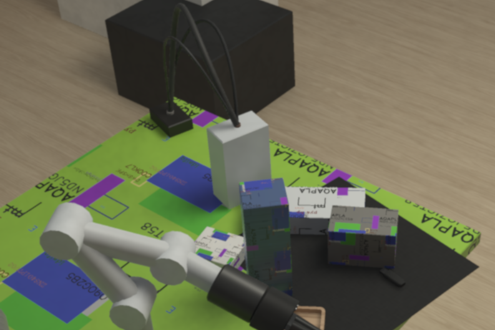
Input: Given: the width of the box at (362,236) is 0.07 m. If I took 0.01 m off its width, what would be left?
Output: 0.06 m
